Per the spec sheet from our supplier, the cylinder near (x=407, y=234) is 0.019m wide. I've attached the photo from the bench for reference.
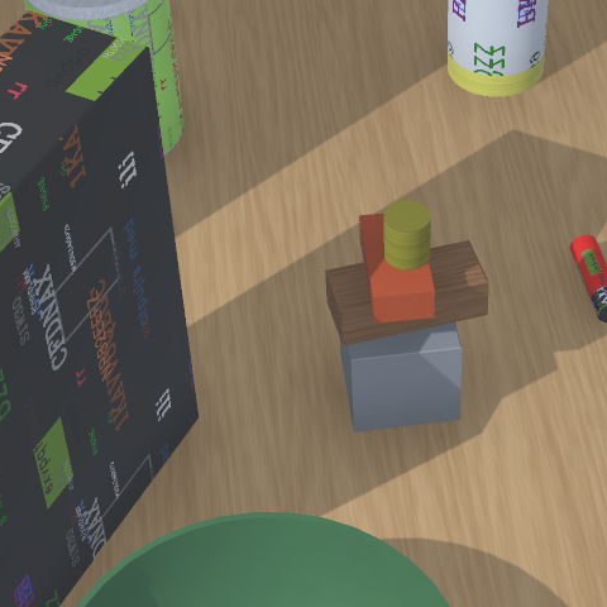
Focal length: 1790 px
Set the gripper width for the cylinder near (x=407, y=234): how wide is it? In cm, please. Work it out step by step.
True size ≈ 1.9 cm (given)
Answer: 1.9 cm
